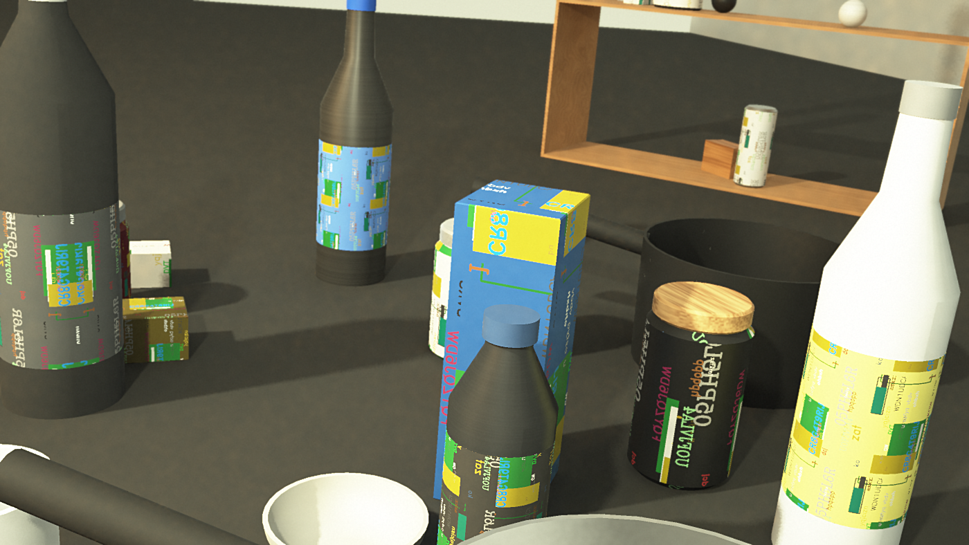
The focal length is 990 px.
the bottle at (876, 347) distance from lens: 56.1 centimeters.
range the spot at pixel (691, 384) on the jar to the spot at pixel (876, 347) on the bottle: 14 centimeters.
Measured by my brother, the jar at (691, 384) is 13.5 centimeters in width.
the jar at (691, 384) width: 13.5 centimeters.
